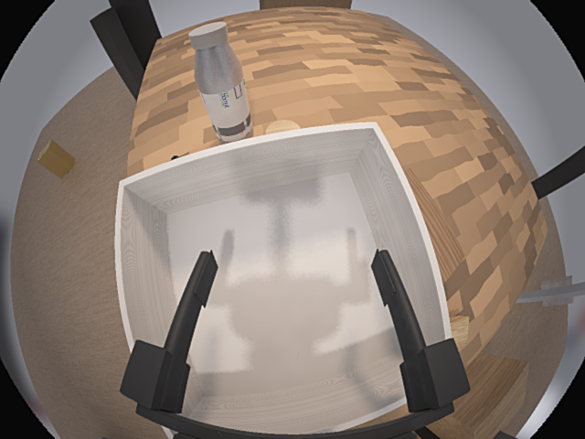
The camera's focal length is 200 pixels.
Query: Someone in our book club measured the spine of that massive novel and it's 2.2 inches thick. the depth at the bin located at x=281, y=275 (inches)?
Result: 6.9 inches
